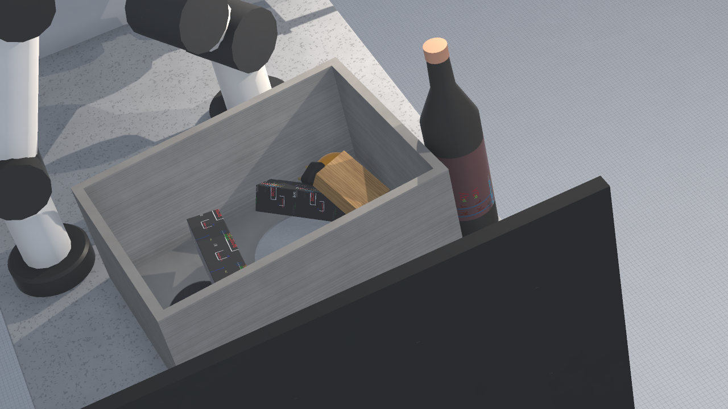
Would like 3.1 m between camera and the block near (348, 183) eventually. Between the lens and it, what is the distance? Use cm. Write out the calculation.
True size ≈ 7.3 cm
Opposite edges: (326, 165), (368, 202)
Apparent size = √((368 − 326)² + (202 − 165)²) = 56 px
Focal length ≈ 1520 px
Depth = focal length × true size ÷ apparent size = 1520 × 7.3 ÷ 56 = 198.1 cm
